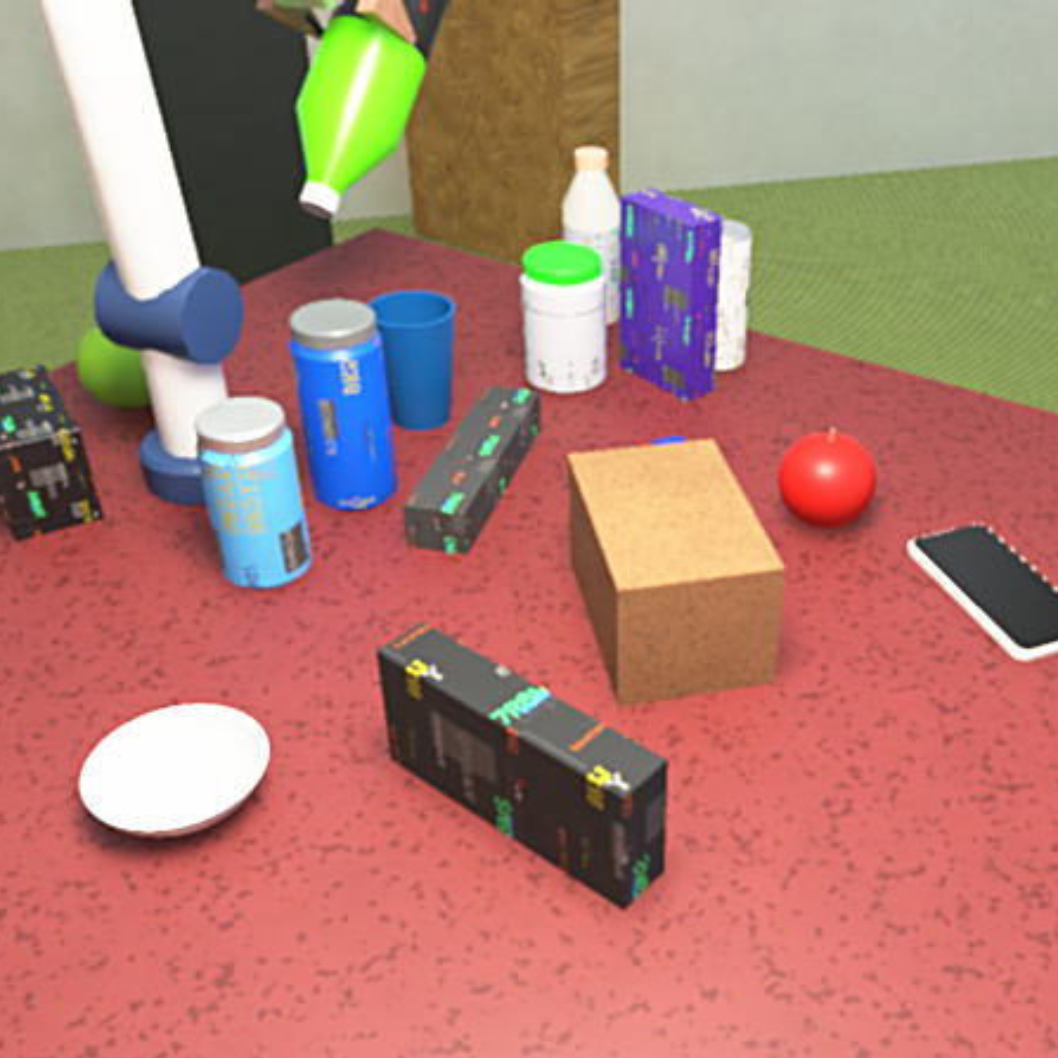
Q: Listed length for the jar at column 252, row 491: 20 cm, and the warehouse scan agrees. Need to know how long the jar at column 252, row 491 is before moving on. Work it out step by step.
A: Physical span ≈ 20.0 cm (your figure)
Answer: 20.0 cm
